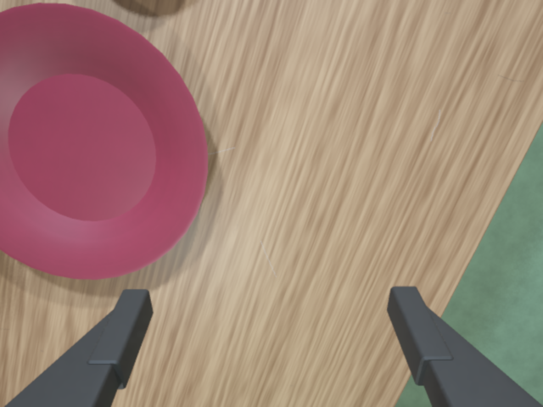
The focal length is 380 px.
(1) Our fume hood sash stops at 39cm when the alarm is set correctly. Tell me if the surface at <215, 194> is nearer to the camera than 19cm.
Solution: No.
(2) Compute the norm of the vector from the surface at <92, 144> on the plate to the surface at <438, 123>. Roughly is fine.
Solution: ~24cm.
